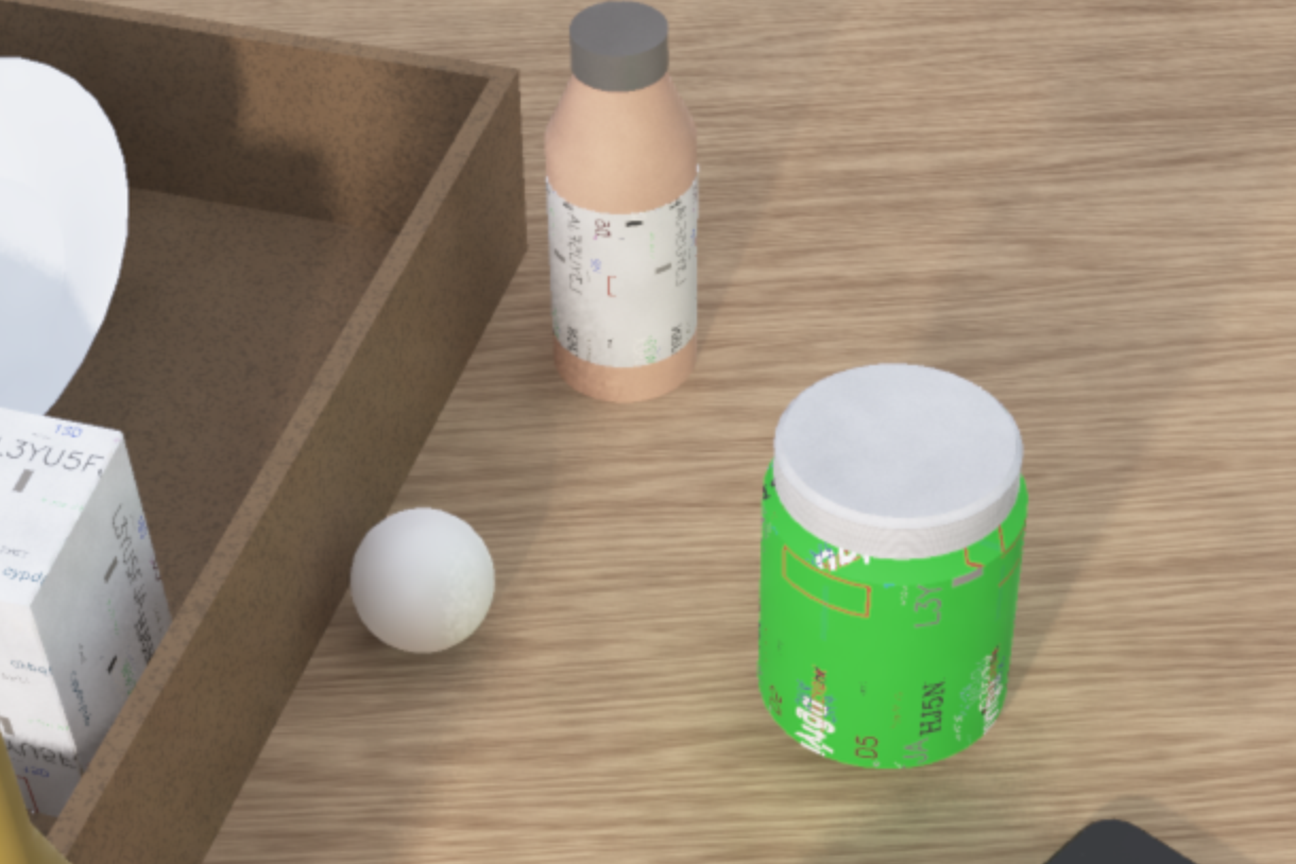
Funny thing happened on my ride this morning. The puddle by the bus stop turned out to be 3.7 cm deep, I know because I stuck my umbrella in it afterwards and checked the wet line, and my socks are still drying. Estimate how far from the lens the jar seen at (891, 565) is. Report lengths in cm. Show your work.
Real size ~ 6.9 cm
Endpoints: (761, 558), (1018, 573)
Size in pixels = sqrt((1018 - 761)**2 + (573 - 558)**2) = 257 px
Focal length ~ 2850 px
Distance = focal length * real size / size in pixels = 2850 * 6.9 / 257 = 76.5 cm
